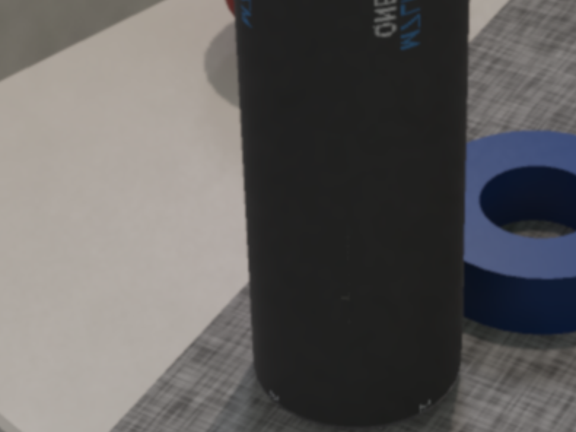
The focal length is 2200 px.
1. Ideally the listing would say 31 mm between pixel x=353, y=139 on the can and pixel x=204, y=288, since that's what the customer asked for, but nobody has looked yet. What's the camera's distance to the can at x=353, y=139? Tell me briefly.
Looks like 488 mm.
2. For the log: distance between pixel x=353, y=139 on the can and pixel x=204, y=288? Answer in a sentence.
It's about 120 mm.
